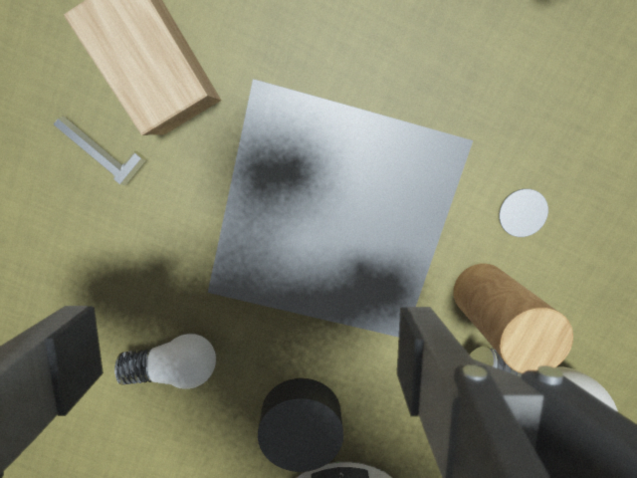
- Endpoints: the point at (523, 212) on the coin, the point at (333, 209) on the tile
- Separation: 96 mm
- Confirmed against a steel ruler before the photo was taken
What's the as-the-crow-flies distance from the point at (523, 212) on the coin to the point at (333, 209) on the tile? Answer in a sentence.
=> Measured point to point, the point at (523, 212) on the coin and the point at (333, 209) on the tile are 96 mm apart.
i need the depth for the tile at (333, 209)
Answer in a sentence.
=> The camera sees the tile at (333, 209) at a depth of 208 mm.
